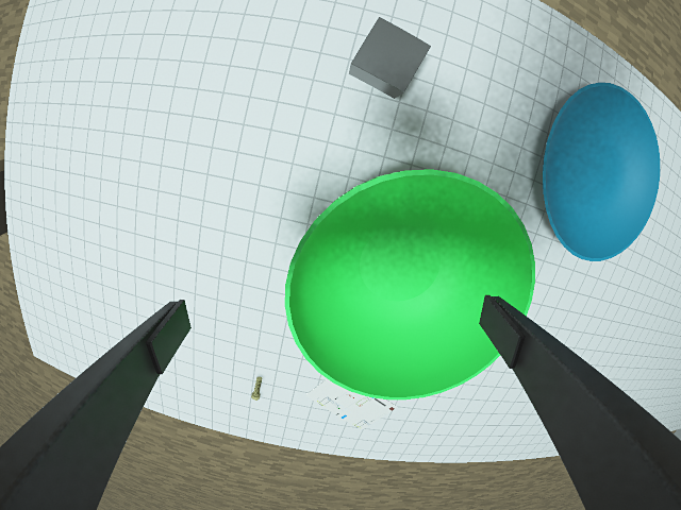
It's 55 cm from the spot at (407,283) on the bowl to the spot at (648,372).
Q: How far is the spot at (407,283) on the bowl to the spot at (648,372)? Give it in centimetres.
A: 55 cm
